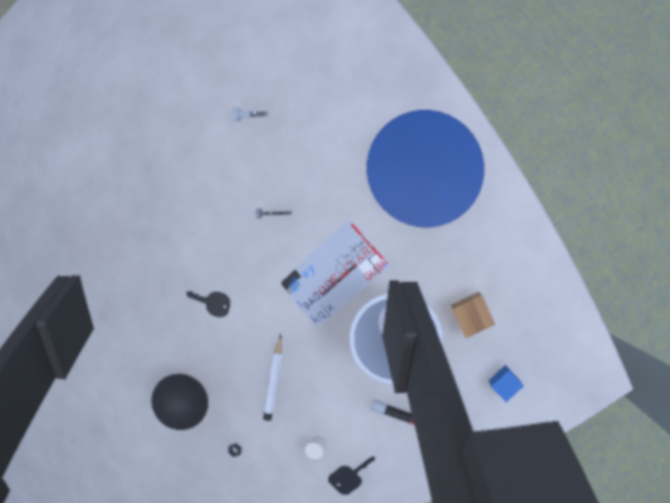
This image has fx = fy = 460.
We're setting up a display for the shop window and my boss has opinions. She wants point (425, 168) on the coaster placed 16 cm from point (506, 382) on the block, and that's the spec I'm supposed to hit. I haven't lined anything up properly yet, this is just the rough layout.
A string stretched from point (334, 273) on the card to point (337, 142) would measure 12 cm.
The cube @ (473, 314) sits 35 cm from the camera.
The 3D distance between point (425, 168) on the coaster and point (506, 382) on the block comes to 19 cm.
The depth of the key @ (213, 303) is 43 cm.
